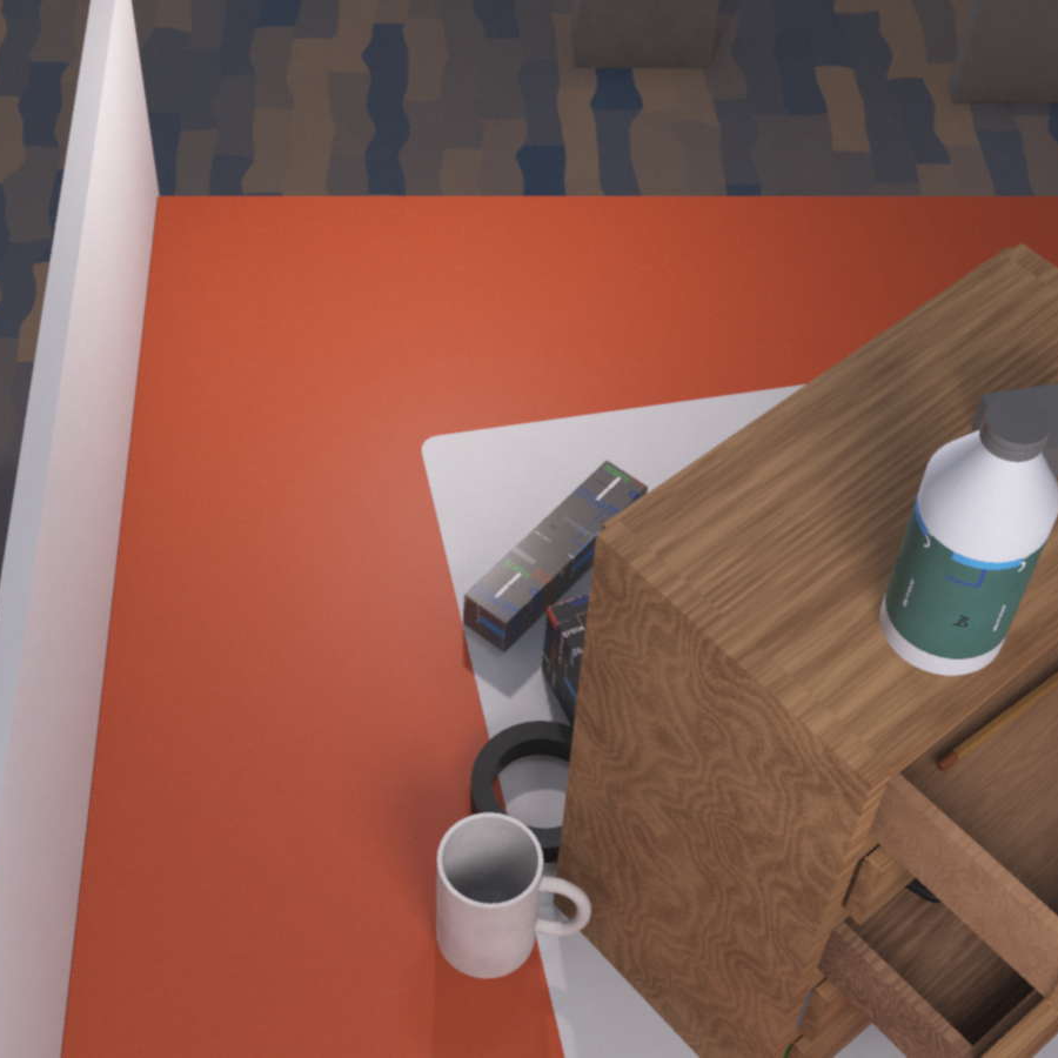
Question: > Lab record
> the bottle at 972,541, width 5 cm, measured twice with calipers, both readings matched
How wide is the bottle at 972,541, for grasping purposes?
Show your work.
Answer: Real span ≈ 5.0 cm (as stated)
No estimate is needed, so the answer is 5.0 cm.
